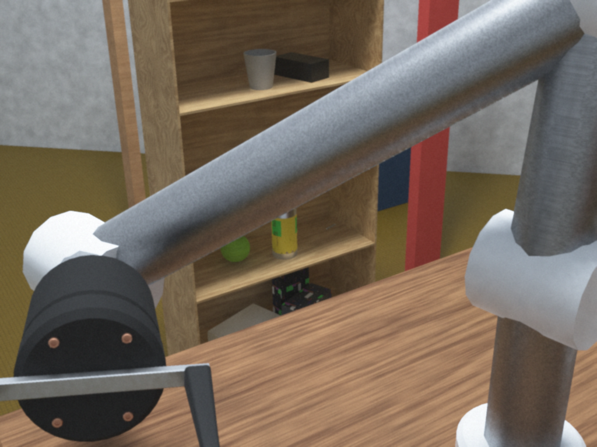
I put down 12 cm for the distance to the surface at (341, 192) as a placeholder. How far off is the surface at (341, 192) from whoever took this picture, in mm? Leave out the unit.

1914

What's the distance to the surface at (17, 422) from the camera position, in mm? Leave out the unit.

594

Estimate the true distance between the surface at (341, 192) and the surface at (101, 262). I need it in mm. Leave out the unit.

1513

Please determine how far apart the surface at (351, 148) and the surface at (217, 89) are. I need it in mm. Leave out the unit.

1185

